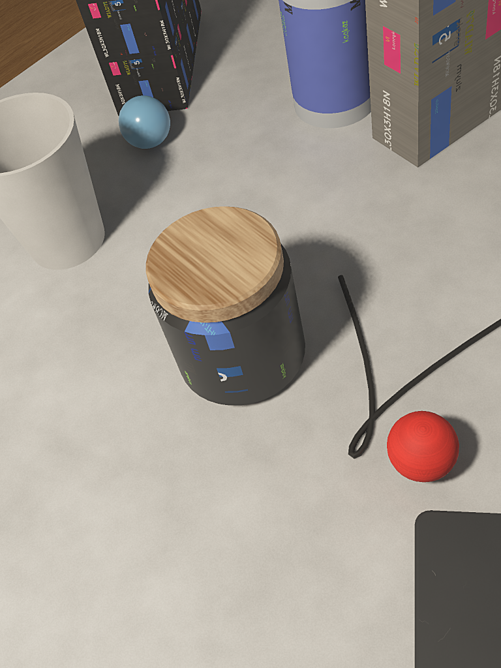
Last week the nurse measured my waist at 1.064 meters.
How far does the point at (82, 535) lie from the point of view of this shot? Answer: around 0.468 meters
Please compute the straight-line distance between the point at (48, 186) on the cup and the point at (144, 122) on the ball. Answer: around 0.139 meters
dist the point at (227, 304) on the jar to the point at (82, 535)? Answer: around 0.167 meters
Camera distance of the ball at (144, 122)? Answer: around 0.637 meters
